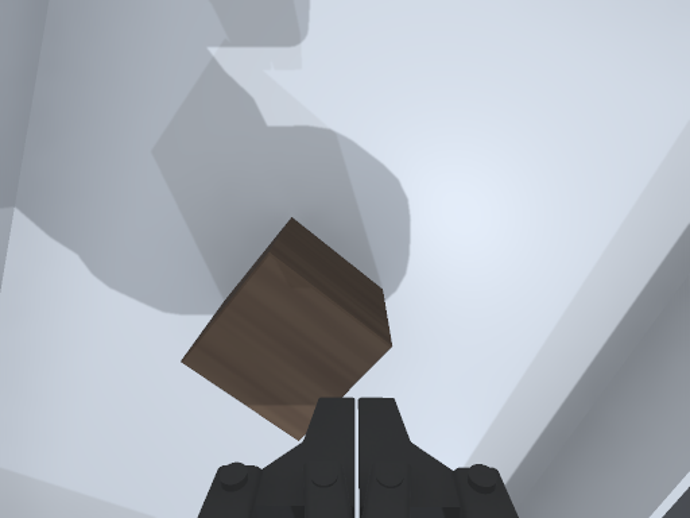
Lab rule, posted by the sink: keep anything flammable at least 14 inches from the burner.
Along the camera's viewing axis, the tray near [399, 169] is 5.4 inches out.
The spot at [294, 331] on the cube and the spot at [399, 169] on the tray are 2.5 inches apart.
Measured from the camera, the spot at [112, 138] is 5.3 inches away.
